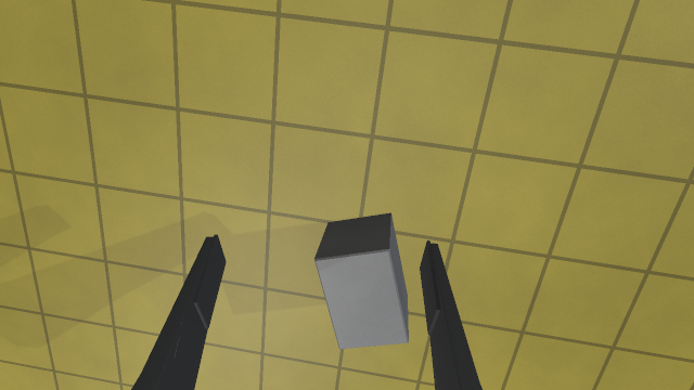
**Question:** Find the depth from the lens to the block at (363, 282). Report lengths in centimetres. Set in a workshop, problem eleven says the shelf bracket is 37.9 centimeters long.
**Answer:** around 16 centimeters

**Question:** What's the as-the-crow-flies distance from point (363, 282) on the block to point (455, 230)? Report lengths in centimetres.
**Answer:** around 5.2 centimeters

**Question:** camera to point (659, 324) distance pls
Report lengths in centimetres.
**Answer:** around 19 centimeters

